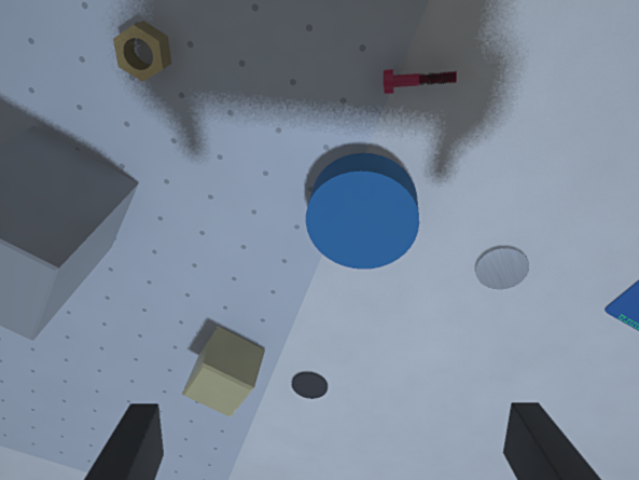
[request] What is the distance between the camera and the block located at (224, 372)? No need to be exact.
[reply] 11 inches
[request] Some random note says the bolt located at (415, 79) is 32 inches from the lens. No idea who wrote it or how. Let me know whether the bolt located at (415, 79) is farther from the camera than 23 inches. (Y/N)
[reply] N
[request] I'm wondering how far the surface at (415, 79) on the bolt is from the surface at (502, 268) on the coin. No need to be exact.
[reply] 4 inches
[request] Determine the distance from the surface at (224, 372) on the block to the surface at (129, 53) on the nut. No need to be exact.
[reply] 6 inches
